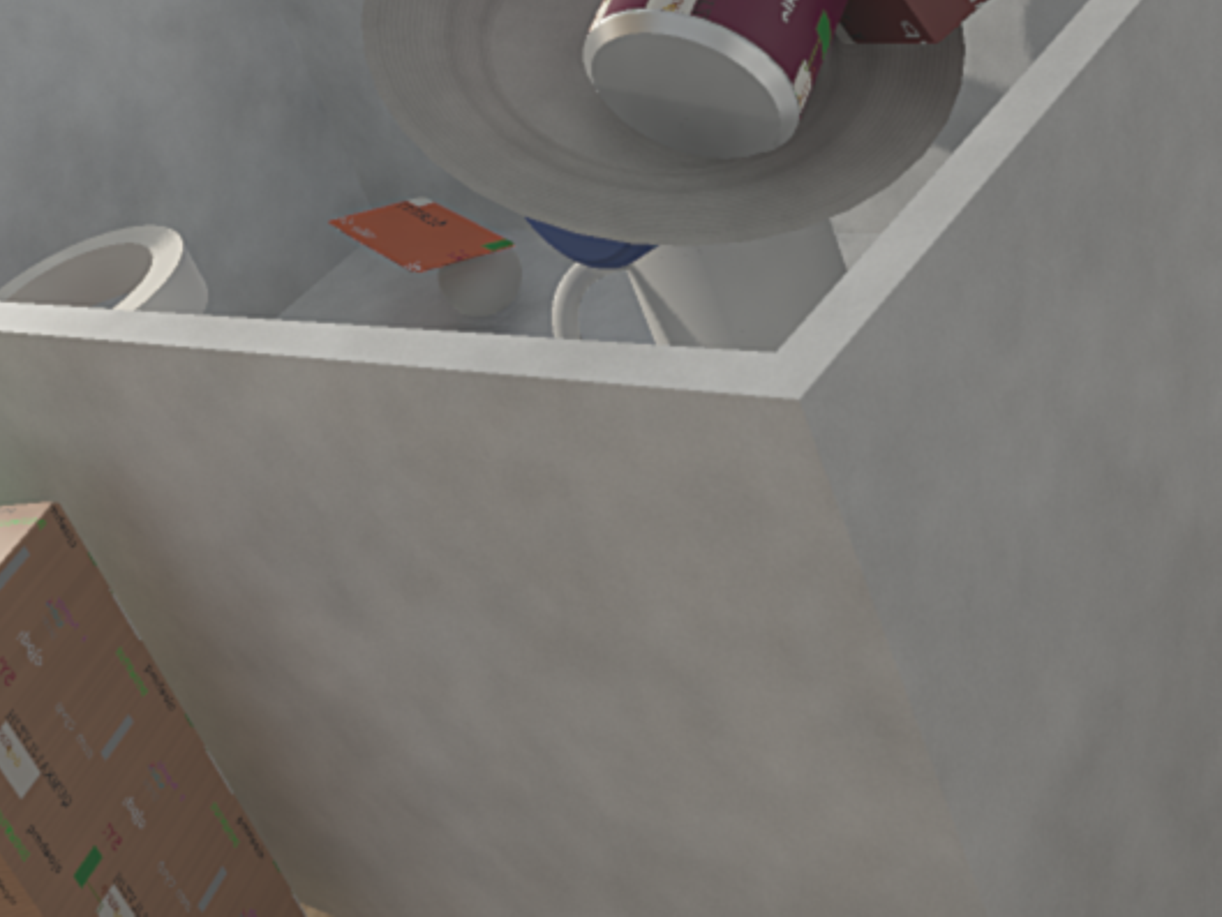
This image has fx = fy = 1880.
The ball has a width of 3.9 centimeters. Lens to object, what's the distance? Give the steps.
Physical size = 3.9 cm (as stated)
Opposite edges: (445, 296), (520, 275)
Size in pixels = √((520 − 445)² + (296 − 275)²) = 78 px
Depth = focal length × physical size ÷ size in pixels = 1880 × 3.9 ÷ 78 = 94.0 cm
